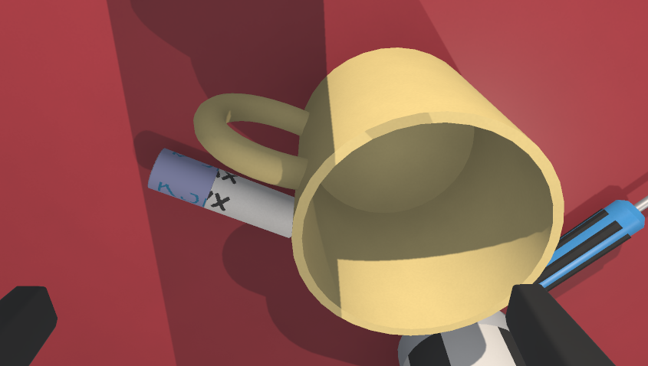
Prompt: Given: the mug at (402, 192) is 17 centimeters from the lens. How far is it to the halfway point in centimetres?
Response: 8.5

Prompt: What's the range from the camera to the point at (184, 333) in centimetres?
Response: 20.8

